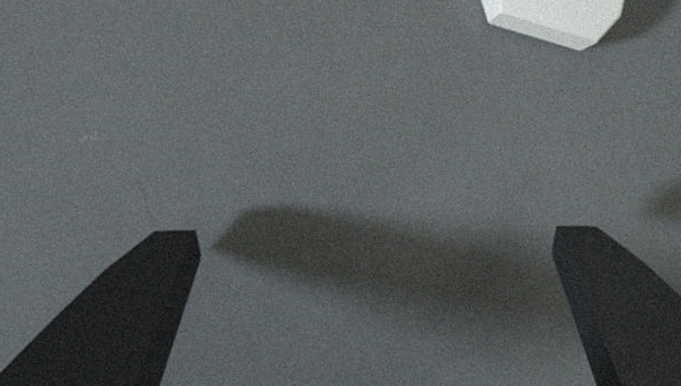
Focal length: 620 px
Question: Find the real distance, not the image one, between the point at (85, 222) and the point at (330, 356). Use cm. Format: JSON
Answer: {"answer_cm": 5.1}

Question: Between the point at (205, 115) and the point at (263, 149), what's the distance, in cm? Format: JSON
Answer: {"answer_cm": 1.2}

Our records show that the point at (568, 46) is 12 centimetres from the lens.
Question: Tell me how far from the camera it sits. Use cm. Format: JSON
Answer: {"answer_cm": 12}

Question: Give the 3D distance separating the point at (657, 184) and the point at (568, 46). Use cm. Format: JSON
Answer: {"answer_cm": 3.4}

